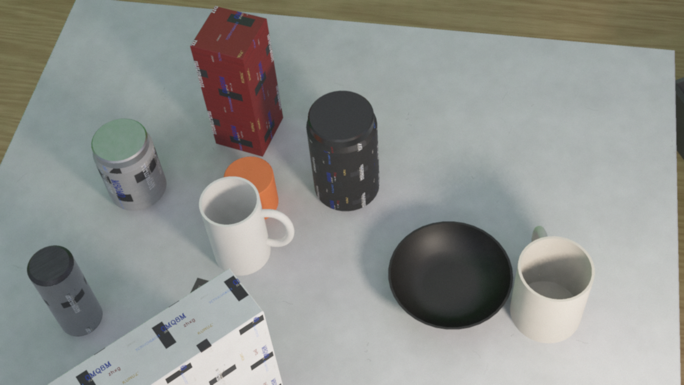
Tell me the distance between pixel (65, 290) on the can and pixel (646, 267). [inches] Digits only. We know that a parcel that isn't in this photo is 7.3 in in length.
27.4

